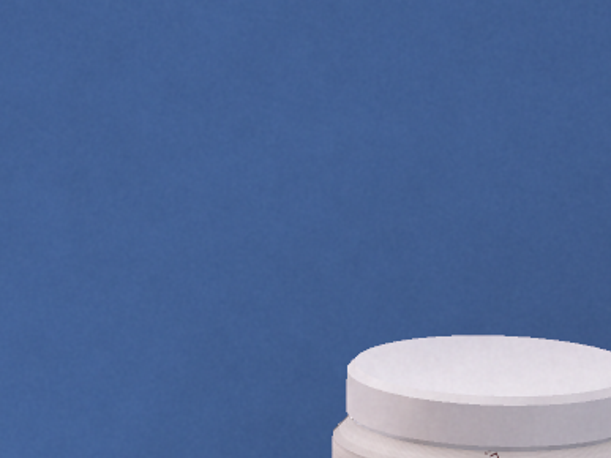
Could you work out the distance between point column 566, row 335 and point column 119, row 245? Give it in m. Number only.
0.144
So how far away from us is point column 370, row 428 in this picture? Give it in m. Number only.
1.172
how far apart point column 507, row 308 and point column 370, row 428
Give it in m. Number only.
0.147
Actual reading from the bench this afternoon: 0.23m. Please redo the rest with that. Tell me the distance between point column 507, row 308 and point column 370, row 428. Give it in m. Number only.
0.23
